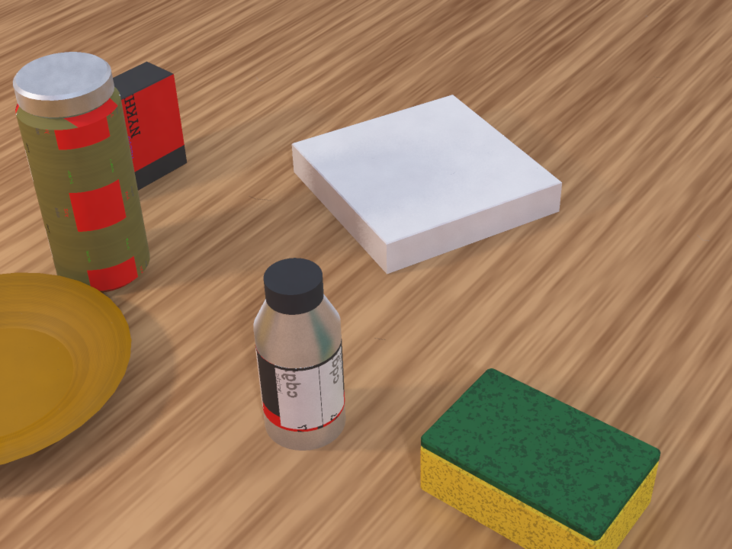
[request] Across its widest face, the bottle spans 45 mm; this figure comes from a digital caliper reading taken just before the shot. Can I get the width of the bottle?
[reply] 45 mm
